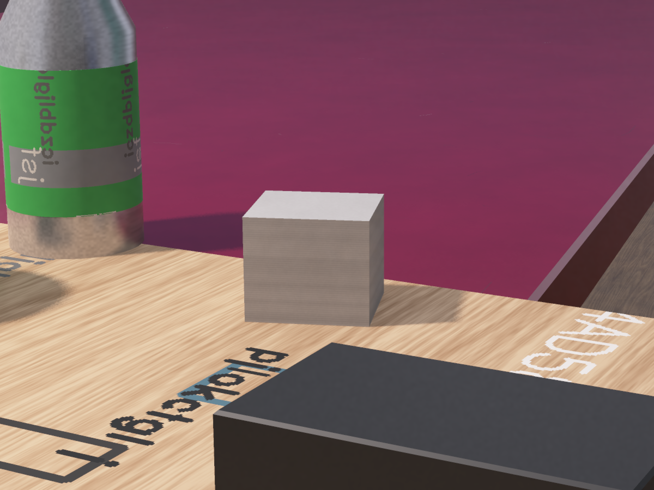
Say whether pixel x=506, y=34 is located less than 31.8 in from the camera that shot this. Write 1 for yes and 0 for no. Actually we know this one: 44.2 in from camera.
0
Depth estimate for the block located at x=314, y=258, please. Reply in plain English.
The depth is 18.3 in.
